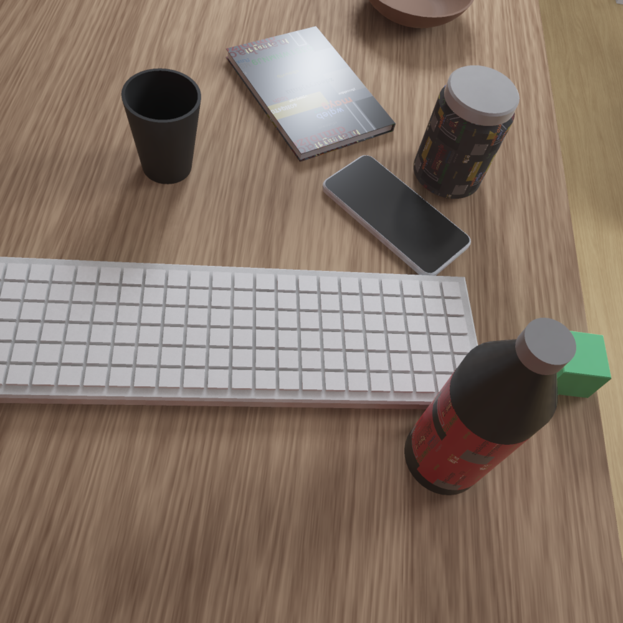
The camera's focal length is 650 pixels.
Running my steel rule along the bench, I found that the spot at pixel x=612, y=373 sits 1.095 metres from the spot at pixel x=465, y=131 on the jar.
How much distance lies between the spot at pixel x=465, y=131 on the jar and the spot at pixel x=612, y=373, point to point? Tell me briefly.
According to the information above, 1.095 metres.
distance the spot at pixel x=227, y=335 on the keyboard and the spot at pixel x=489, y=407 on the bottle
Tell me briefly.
I get 0.235 metres.
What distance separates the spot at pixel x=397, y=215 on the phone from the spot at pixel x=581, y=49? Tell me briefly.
1.841 metres
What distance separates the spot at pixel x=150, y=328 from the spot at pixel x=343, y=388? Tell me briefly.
I get 0.166 metres.
